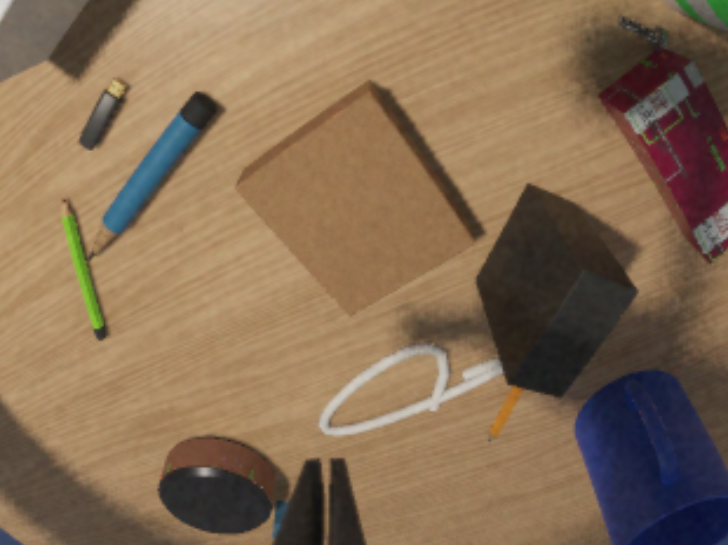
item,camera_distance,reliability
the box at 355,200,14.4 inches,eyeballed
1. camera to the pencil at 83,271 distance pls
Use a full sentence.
In camera coordinates, the pencil at 83,271 has a depth of 11.4 inches.
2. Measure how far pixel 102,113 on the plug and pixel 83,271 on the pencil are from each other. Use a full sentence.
Measured point to point, pixel 102,113 on the plug and pixel 83,271 on the pencil are 3.8 inches apart.
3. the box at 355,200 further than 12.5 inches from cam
no
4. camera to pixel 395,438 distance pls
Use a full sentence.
The distance between the lens and pixel 395,438 is 14.7 inches.
